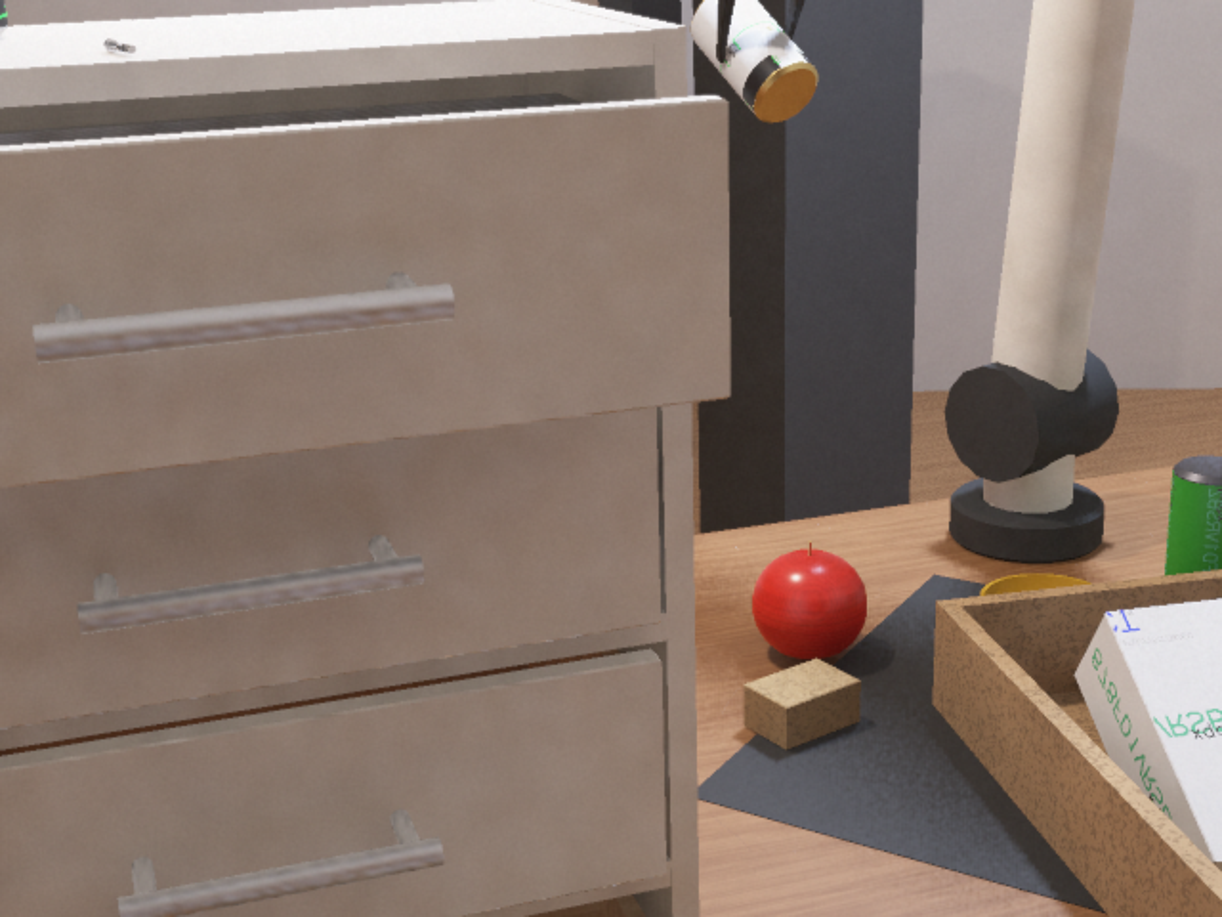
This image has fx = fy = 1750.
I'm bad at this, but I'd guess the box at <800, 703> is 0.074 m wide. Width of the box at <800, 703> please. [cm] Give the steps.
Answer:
Distance ≈ 114.2 cm
Edges: (790, 670), (814, 738)
Apparent span = √((814 - 790)² + (738 - 670)²) = 72 px
Real span = distance · apparent span / focal length = 114.2 · 72 / 1750 = 4.7 cm
